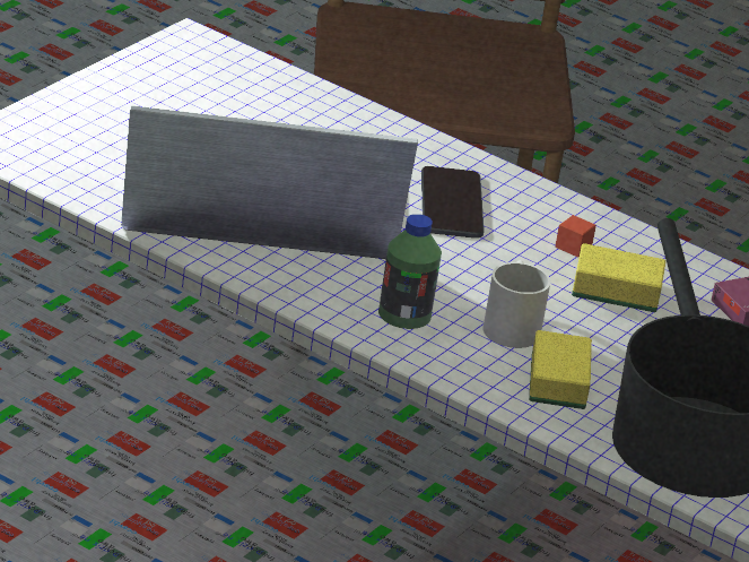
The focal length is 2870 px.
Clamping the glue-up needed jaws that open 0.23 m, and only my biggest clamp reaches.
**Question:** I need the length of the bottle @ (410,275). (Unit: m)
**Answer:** 0.14

